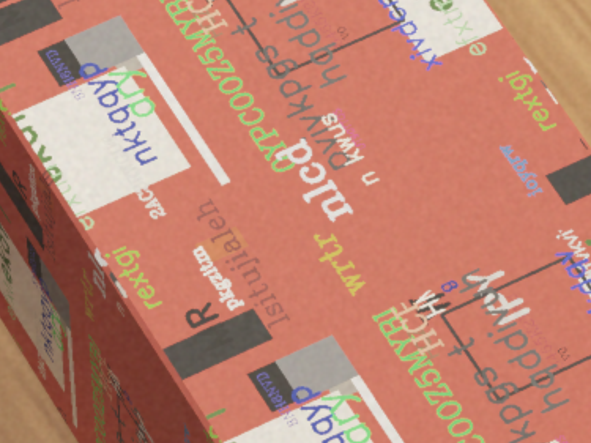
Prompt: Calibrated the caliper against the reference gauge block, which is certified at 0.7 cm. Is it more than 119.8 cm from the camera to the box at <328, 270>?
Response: No.

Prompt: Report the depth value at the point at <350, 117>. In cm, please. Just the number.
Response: 92.7

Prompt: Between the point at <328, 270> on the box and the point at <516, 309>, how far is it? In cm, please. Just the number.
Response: 3

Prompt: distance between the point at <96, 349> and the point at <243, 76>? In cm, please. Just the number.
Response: 4.9

